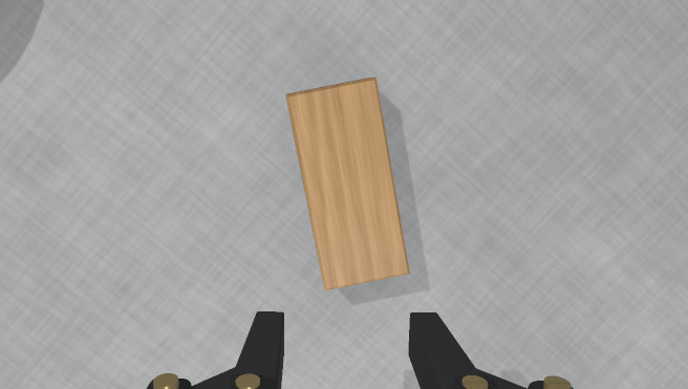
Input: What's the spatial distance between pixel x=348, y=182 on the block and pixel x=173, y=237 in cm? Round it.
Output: 8
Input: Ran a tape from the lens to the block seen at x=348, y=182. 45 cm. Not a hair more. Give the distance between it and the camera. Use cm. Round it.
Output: 45
